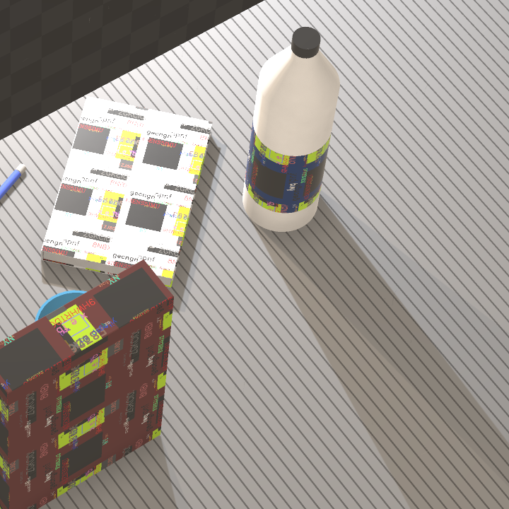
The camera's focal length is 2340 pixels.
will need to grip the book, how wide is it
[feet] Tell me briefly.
Something like 0.5 ft.

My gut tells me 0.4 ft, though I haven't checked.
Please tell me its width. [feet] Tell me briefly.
0.5 ft or so.

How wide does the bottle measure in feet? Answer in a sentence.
I'd put it at 0.3 ft.

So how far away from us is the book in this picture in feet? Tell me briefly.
Somewhere near 8.9 ft.

